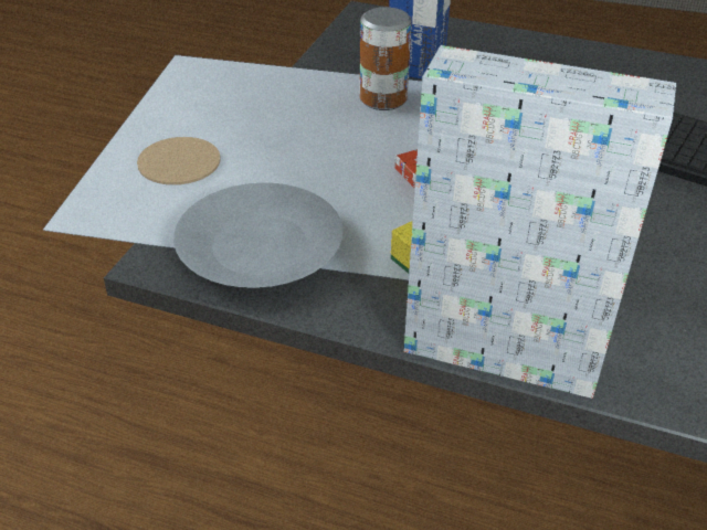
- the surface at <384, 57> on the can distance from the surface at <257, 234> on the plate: 13 inches
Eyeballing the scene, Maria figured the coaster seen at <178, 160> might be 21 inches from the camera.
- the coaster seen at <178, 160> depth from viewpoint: 43 inches
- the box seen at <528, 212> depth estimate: 28 inches
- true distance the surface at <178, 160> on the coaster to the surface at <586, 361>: 22 inches
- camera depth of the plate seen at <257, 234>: 38 inches
